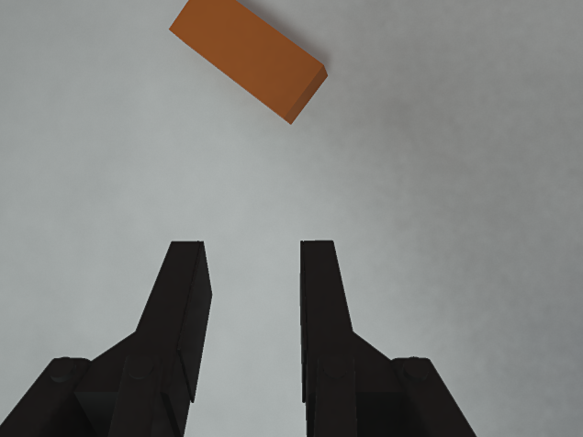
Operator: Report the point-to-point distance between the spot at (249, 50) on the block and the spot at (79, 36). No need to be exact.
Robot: around 13 cm
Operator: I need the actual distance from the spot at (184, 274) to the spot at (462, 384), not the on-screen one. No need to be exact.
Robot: around 23 cm
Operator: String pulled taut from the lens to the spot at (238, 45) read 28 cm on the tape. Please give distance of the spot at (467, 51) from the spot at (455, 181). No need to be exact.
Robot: around 8 cm
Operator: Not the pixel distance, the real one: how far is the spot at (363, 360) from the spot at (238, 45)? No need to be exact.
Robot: around 23 cm
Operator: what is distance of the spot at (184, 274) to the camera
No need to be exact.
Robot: around 11 cm
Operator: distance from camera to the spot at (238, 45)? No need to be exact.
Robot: 28 cm
